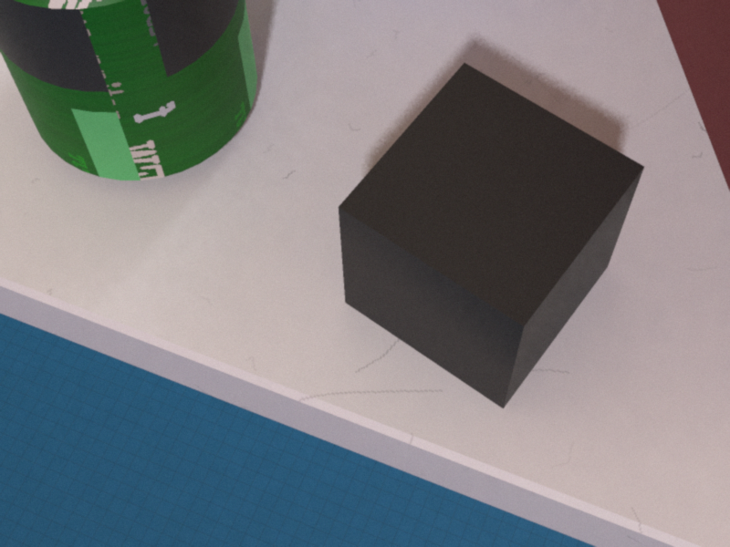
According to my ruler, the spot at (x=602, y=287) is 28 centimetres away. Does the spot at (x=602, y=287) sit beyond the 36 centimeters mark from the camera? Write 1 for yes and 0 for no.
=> 0
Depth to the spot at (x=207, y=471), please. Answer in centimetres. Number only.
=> 107.4
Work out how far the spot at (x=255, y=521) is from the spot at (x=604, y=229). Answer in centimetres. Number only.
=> 85.5
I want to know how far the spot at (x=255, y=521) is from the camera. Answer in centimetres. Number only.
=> 105.3
